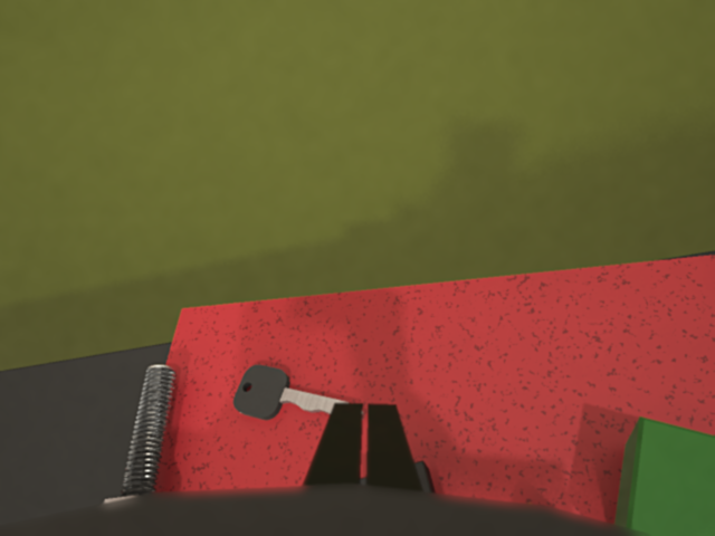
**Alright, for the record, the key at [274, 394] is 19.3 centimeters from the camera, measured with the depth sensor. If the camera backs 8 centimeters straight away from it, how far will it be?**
27.3 centimeters.

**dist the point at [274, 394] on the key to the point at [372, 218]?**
42.4 centimeters.

